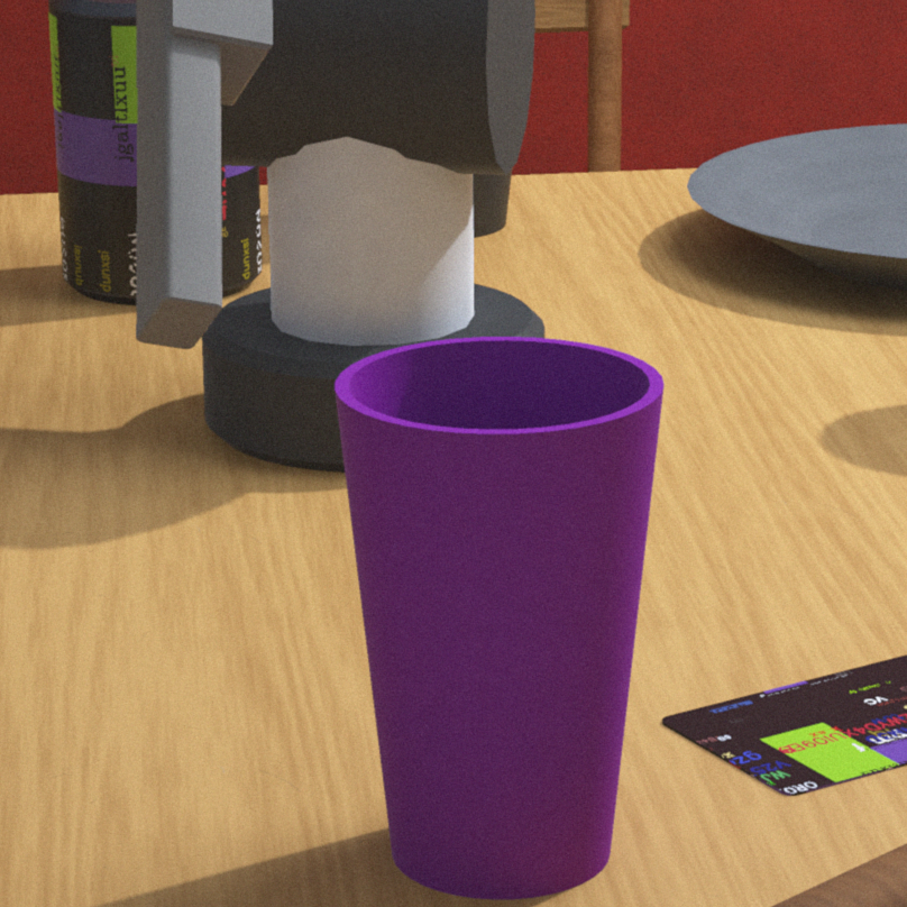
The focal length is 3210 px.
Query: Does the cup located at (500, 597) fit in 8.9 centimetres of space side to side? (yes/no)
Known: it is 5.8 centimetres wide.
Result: yes
